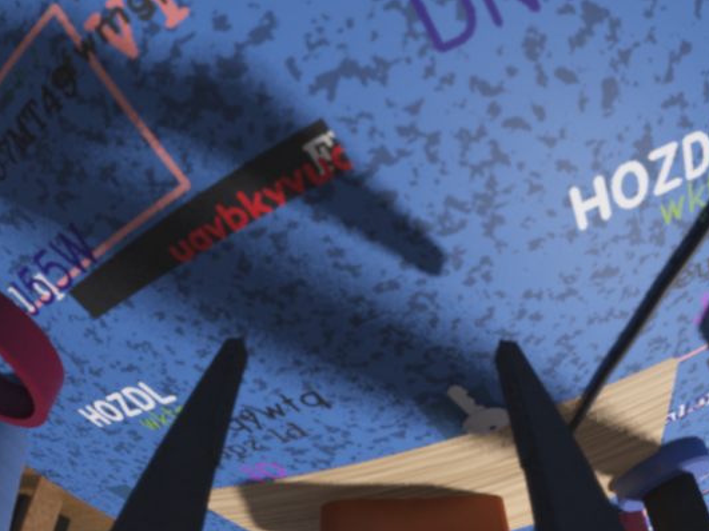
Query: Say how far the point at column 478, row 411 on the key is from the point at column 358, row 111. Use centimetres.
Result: 15.2 cm
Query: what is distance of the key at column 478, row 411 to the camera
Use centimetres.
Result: 19.7 cm
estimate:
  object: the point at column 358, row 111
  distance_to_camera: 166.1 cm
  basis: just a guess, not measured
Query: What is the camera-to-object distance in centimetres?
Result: 11.8 cm
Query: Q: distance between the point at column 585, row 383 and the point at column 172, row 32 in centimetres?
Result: 22.9 cm
